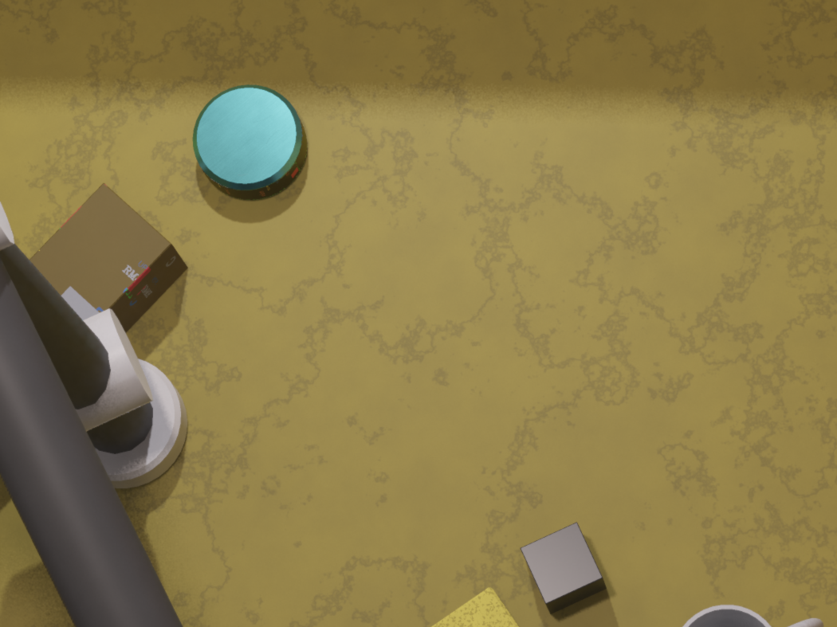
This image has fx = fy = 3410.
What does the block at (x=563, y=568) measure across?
0.05 meters
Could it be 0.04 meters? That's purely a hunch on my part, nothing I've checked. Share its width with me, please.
0.05 meters
